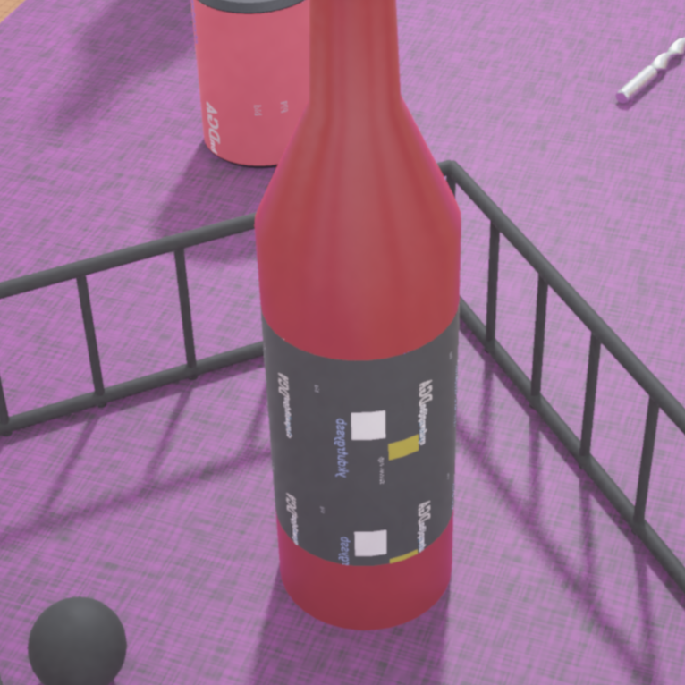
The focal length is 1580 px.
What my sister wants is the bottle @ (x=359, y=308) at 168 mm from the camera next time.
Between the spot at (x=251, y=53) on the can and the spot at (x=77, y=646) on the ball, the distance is 391 mm.
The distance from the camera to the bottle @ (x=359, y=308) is 556 mm.
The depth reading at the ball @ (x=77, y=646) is 620 mm.
